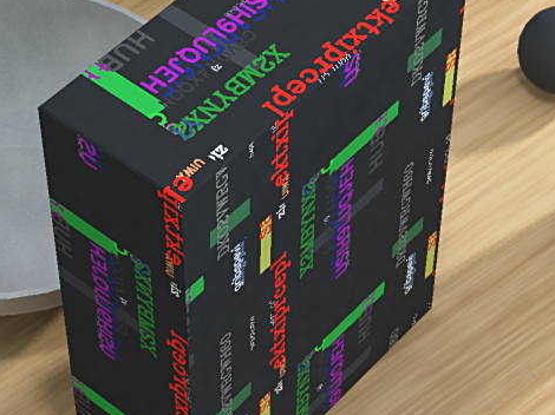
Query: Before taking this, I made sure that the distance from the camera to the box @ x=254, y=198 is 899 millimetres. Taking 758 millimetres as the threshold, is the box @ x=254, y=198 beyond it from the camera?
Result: Yes.
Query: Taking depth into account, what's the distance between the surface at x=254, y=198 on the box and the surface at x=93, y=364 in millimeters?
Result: About 166 millimetres.
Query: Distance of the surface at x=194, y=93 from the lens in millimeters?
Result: About 885 millimetres.
